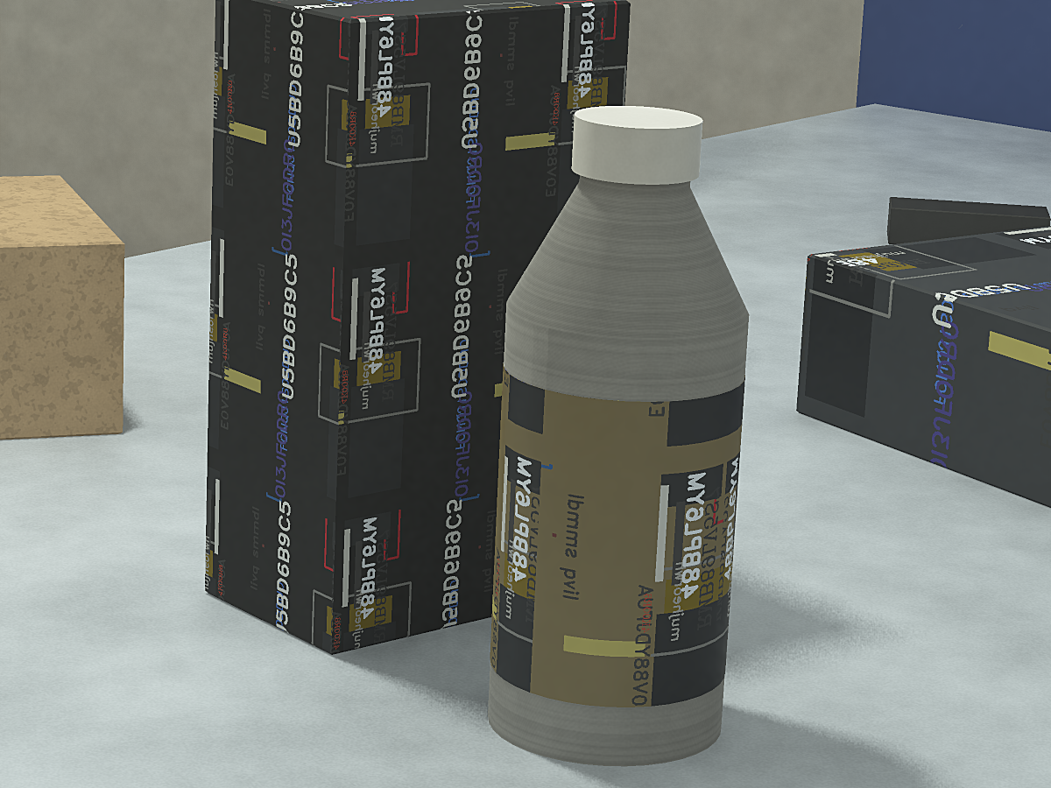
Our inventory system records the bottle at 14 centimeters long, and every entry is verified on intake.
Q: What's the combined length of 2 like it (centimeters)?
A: 28
